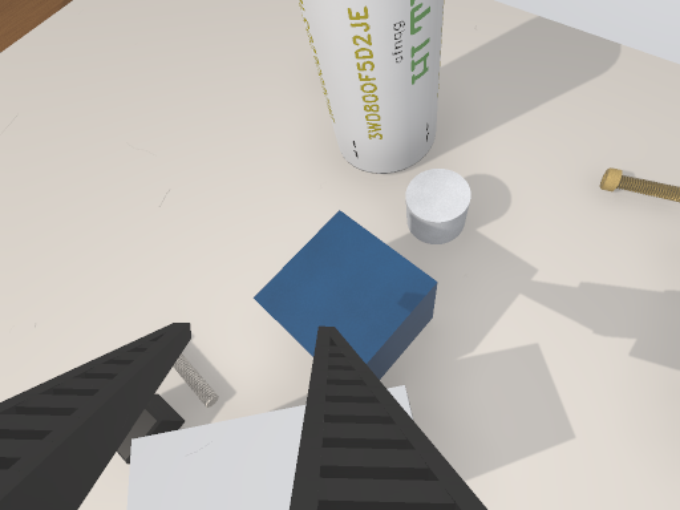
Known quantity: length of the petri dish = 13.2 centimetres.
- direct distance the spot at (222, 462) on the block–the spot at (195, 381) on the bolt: 7.9 centimetres
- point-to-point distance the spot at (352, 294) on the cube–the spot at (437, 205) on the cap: 7.6 centimetres
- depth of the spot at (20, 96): 36.2 centimetres
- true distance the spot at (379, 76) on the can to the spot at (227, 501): 18.2 centimetres
